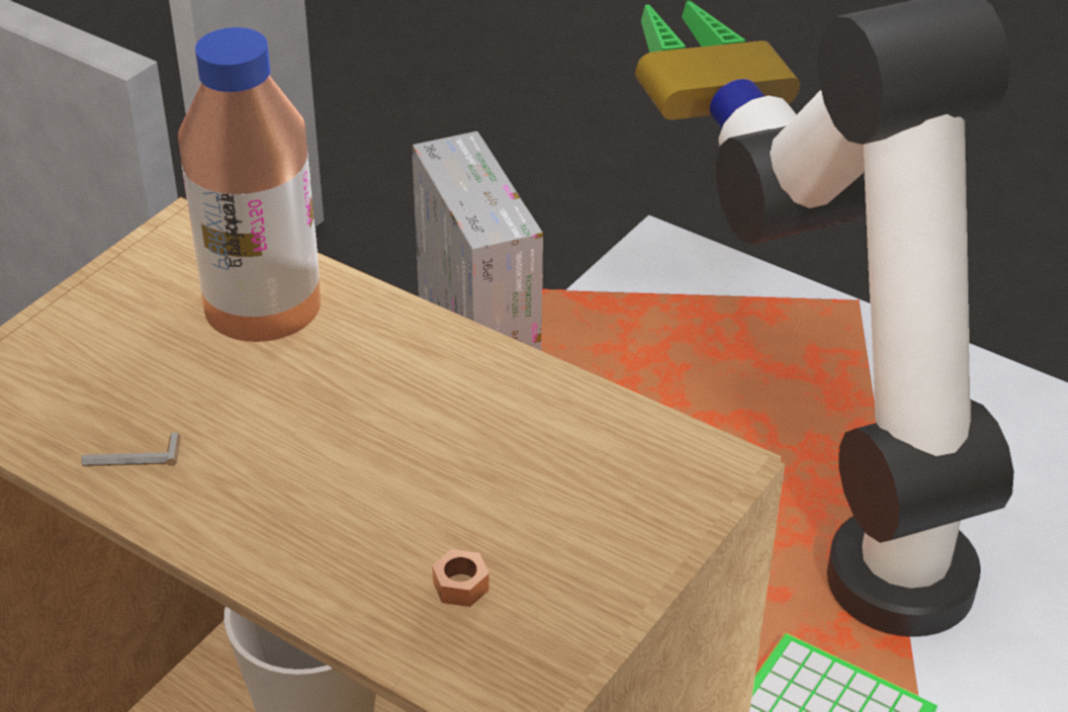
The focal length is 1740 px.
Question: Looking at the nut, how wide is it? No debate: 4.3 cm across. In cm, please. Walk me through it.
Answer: Real span ≈ 4.3 cm (given)
There's nothing to calculate: the width is 4.3 cm.
